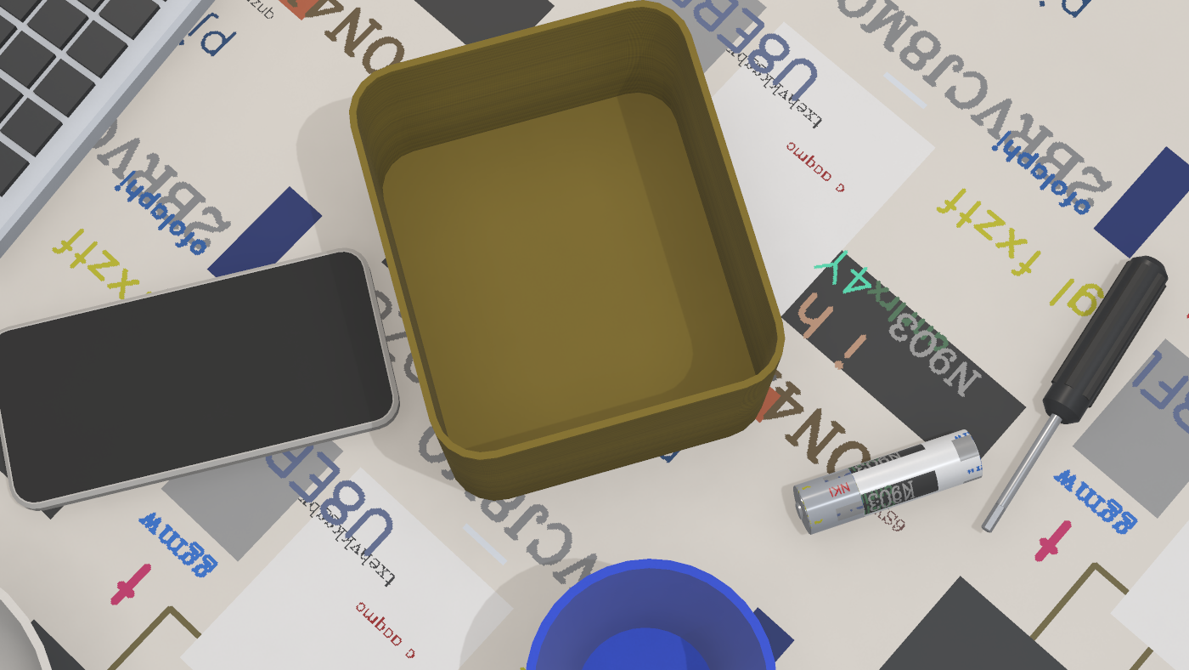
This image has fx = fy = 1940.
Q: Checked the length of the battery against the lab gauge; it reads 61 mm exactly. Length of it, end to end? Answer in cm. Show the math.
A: True size ≈ 6.1 cm (as stated)
Answer: 6.1 cm
